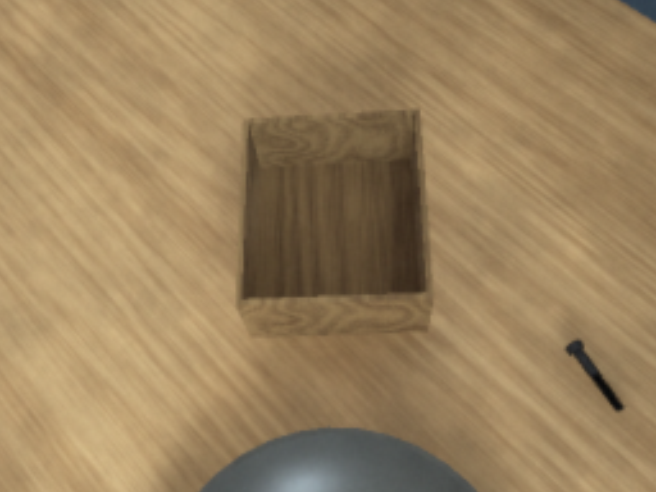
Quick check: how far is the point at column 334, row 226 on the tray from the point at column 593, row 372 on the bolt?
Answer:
Straight line: 16.1 cm.
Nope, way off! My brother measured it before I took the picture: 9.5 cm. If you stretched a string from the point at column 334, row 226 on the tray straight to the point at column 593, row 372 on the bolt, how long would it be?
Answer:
9.5 cm
